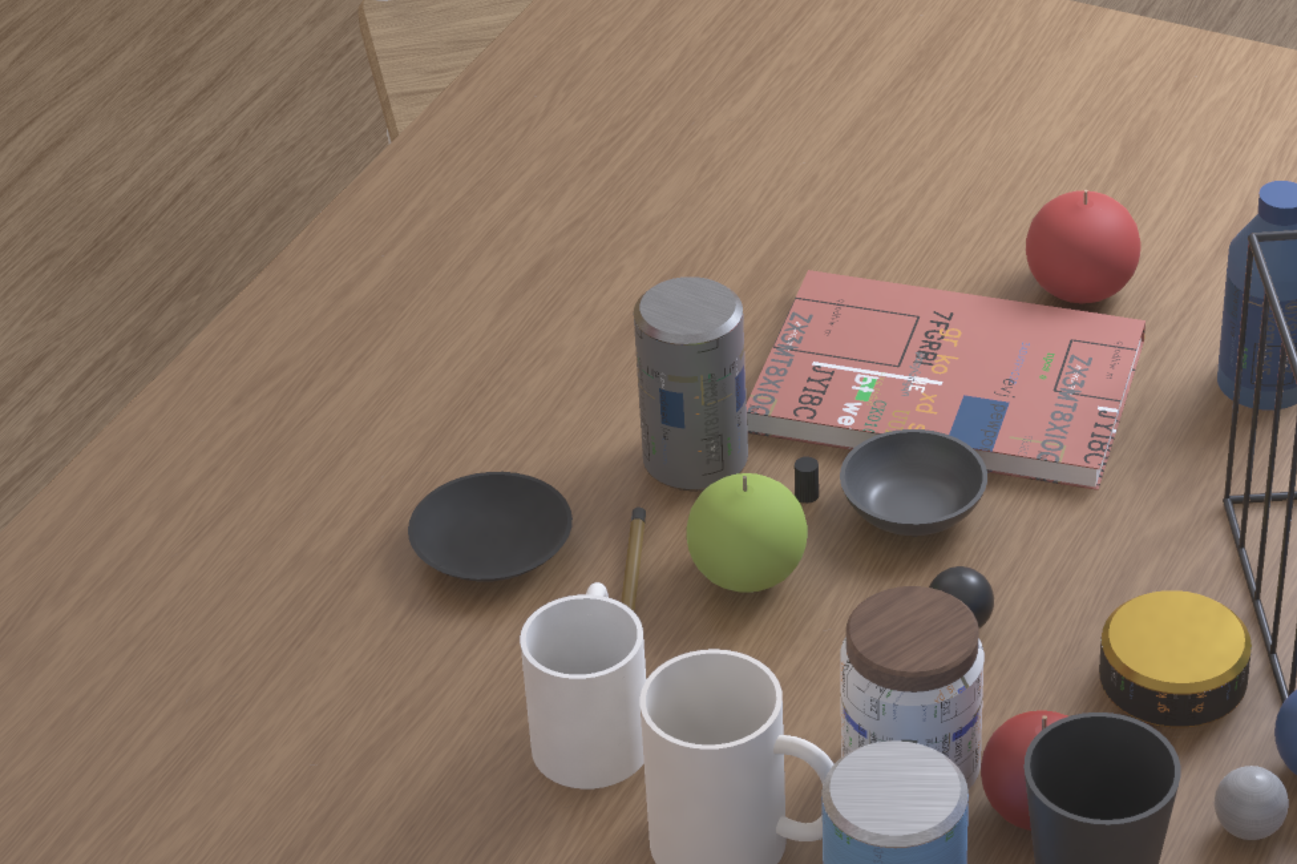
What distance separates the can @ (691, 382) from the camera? I'd say 1.82 m.
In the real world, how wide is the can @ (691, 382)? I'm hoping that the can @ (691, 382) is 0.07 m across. Just about 0.06 m.
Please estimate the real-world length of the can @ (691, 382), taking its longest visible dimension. I make the can @ (691, 382) about 0.13 m.
